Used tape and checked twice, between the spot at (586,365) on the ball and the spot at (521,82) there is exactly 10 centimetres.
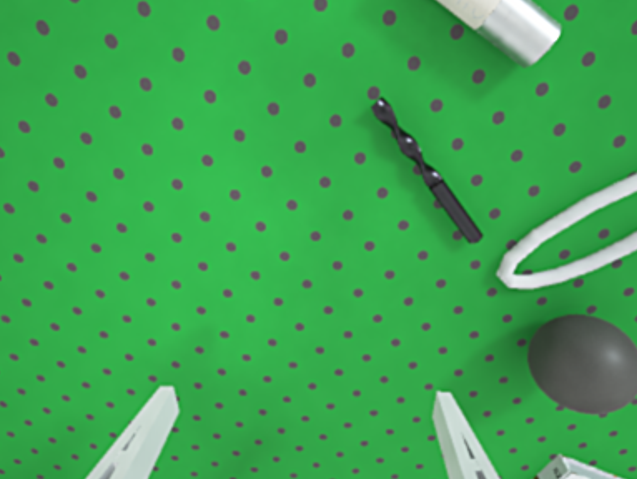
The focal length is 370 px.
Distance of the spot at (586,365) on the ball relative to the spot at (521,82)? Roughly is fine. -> 10 centimetres
